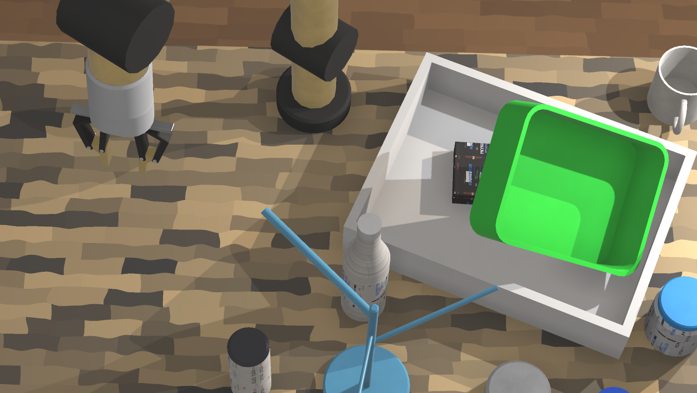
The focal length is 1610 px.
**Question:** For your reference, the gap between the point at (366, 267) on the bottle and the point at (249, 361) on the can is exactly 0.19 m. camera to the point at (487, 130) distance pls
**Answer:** 2.32 m

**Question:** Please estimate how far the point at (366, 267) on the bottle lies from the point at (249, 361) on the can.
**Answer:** 0.19 m

